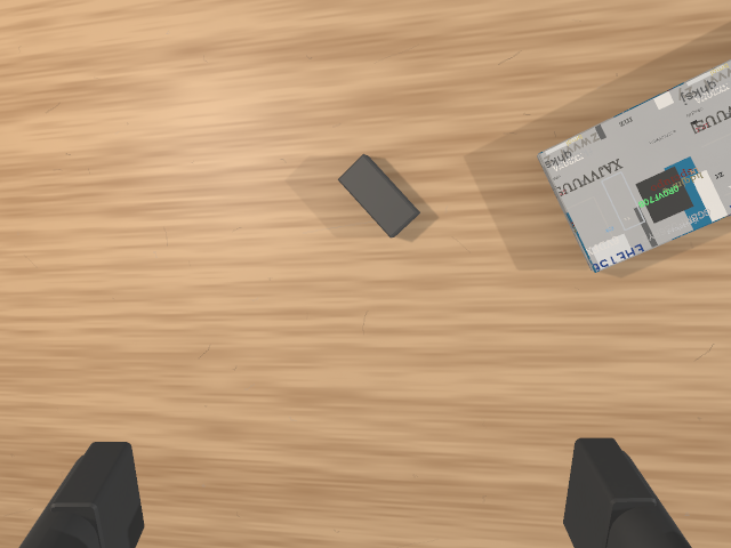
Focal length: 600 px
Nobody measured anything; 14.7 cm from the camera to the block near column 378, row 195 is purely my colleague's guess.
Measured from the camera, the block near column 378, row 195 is 37.1 cm away.
